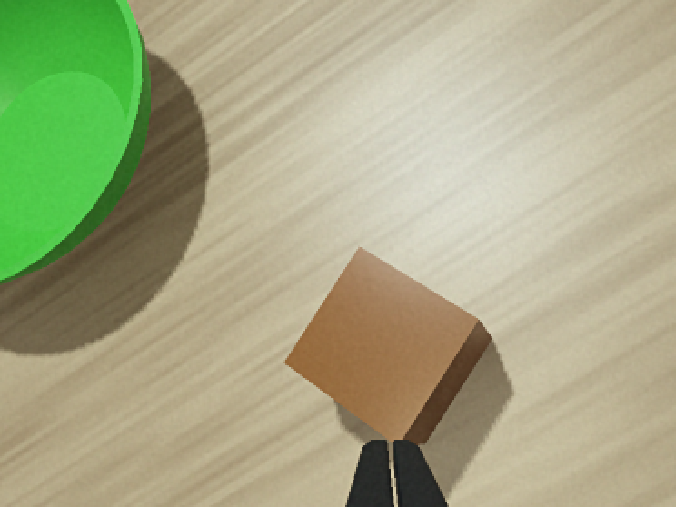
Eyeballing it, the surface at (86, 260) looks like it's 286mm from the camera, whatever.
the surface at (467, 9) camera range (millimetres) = 213
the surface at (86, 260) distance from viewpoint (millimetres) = 234
